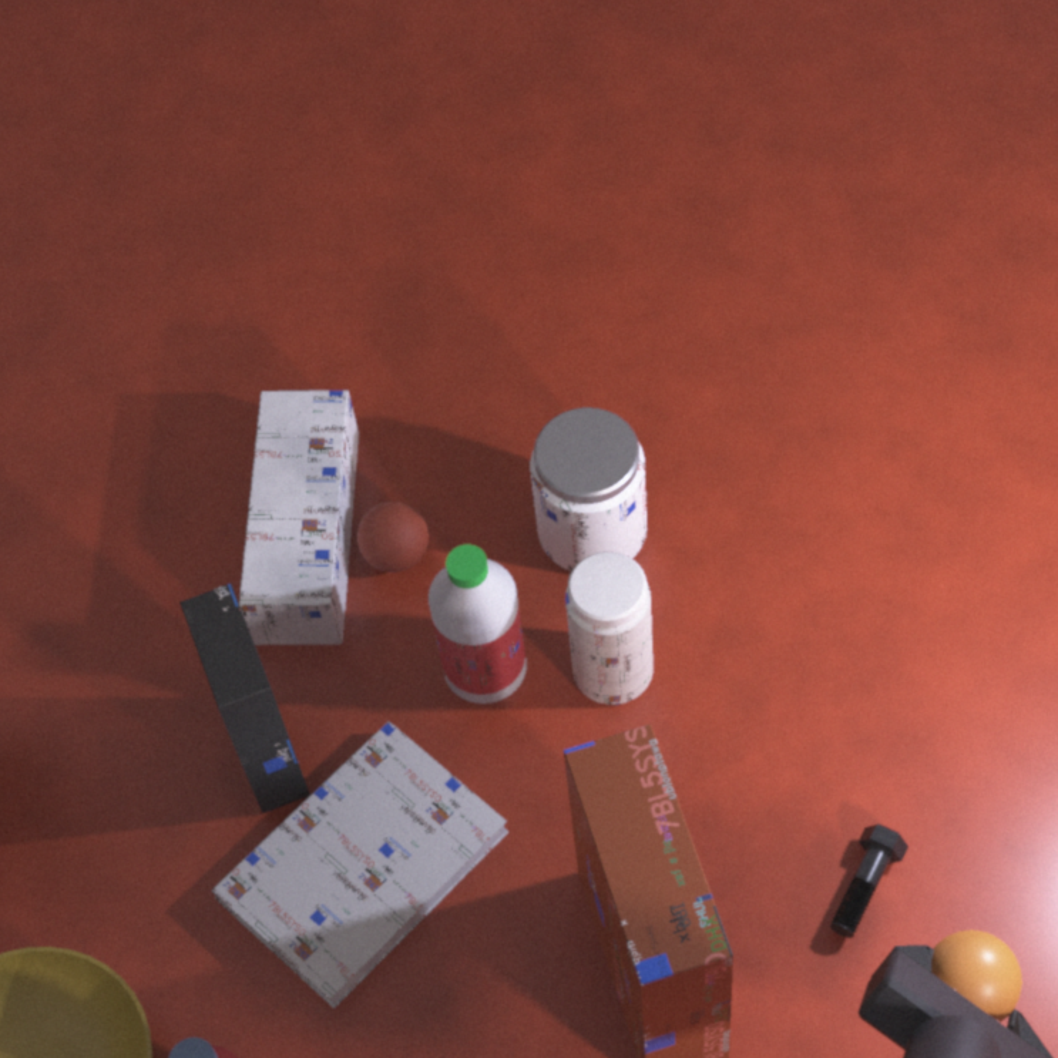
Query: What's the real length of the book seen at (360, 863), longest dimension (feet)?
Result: Roughly 0.6 feet at its longest.
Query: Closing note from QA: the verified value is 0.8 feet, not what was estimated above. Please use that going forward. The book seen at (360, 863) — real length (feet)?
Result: 0.8 feet.
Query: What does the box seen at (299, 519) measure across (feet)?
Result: 0.4 feet
